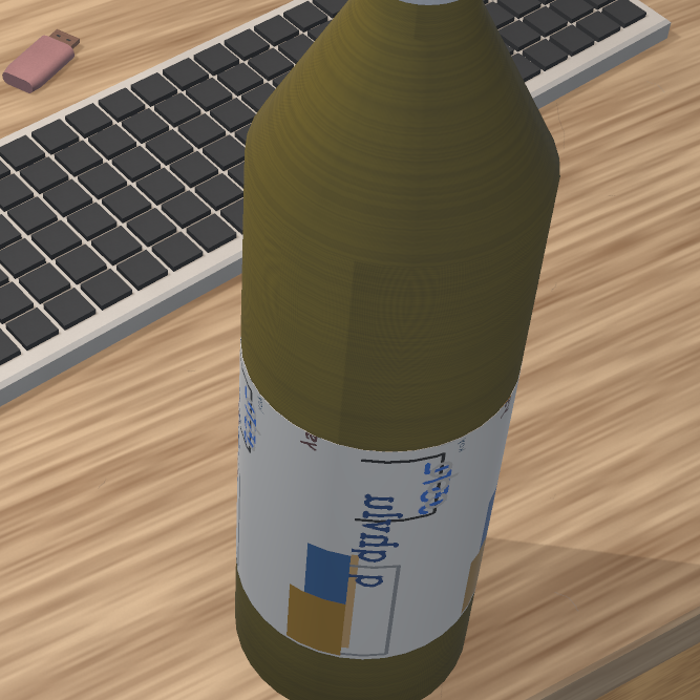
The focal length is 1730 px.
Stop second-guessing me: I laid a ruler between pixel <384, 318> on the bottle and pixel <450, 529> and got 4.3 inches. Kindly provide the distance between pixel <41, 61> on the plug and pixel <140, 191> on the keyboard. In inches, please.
4.4 inches.
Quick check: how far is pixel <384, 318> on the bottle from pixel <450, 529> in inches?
4.3 inches.
